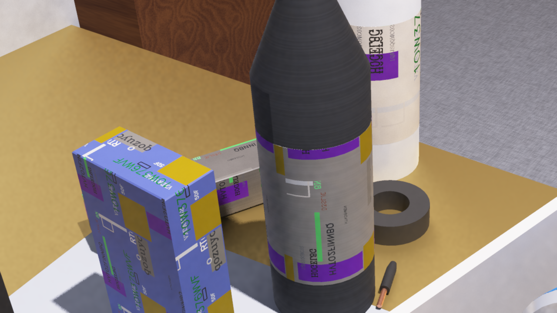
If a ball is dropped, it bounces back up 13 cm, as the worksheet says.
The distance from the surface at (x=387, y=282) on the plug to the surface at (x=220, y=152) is 19.7 cm.
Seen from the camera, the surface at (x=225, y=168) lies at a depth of 70.6 cm.
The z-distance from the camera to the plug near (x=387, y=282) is 61.5 cm.
